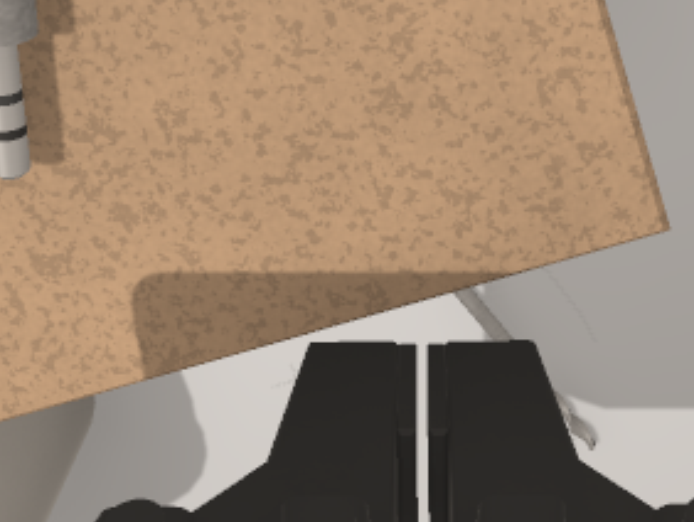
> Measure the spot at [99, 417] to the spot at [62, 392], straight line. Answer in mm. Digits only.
116
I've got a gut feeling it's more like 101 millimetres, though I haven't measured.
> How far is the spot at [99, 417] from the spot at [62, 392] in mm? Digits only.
116
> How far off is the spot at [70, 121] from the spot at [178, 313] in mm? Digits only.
24
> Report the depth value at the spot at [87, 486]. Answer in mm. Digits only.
240
